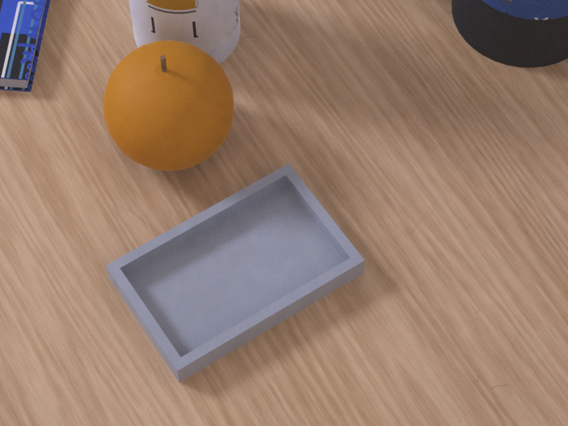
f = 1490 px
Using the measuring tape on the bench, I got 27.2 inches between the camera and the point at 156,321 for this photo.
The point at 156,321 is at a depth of 27.2 inches.
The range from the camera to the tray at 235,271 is 27.7 inches.
